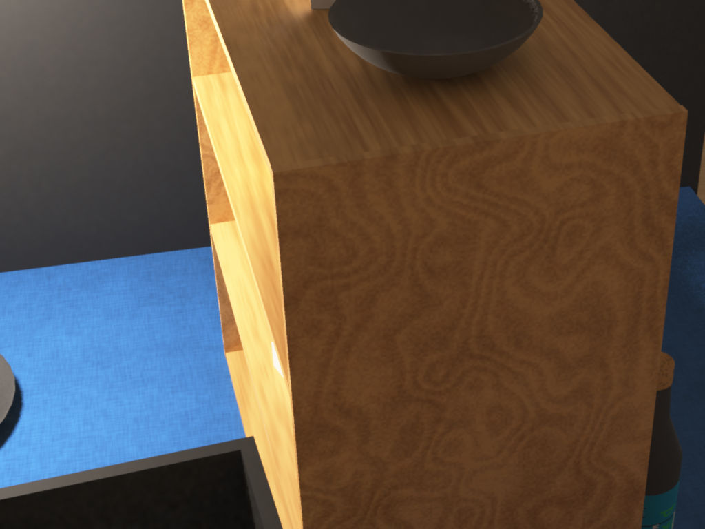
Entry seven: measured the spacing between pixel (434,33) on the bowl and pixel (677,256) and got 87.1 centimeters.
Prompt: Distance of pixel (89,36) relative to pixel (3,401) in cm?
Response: 47.1 centimeters

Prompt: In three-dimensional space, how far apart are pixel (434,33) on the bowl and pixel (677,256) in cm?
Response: 87.1 centimeters

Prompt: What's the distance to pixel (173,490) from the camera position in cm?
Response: 119 centimeters

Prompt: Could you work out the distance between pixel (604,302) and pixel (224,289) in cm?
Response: 69.2 centimeters

